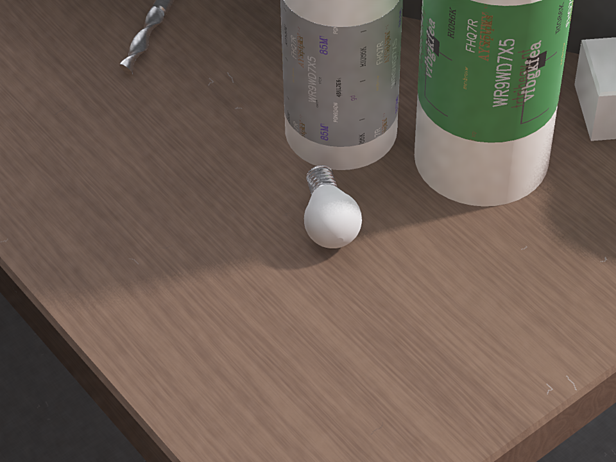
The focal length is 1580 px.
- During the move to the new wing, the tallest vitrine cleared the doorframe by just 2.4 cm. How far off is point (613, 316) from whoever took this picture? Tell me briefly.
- That's 64.7 cm.
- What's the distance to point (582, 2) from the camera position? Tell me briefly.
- About 72.6 cm.
